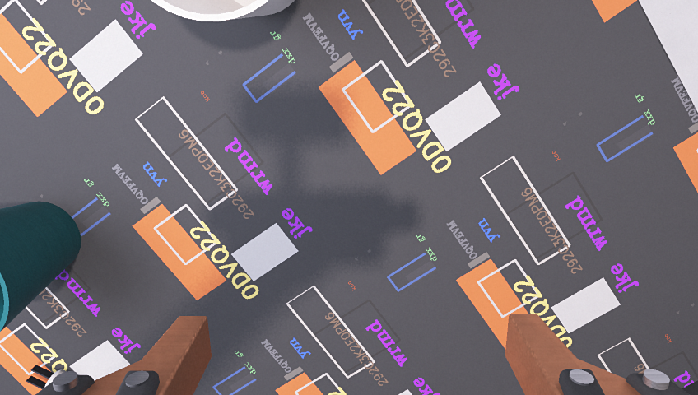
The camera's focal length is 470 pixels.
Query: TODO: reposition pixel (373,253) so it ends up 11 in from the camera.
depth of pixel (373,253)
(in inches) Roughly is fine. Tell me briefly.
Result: About 14 in from the camera.
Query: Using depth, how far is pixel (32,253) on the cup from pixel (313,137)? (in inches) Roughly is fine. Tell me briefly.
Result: About 8 in apart.
